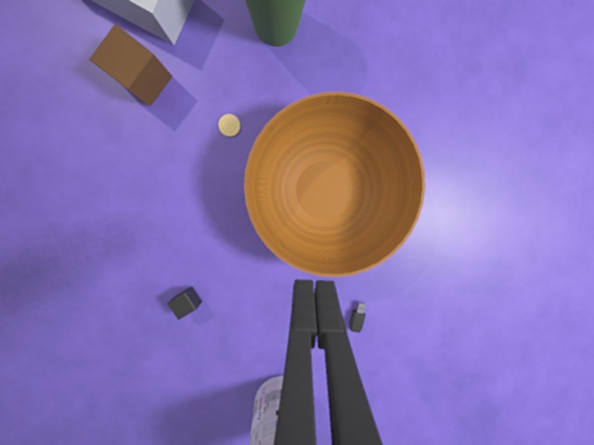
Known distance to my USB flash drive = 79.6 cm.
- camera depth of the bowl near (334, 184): 27.2 cm
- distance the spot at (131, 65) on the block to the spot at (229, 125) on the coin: 9.6 cm
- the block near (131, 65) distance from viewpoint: 21.3 cm
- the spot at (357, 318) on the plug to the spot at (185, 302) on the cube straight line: 19.9 cm
